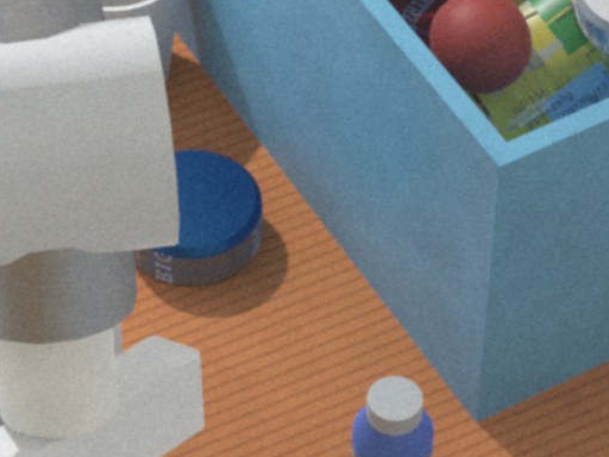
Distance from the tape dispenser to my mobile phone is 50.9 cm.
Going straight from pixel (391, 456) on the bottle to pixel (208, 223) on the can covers 22.1 cm.
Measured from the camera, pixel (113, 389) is 122.5 cm away.
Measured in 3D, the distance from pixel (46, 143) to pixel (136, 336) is 61.3 cm.
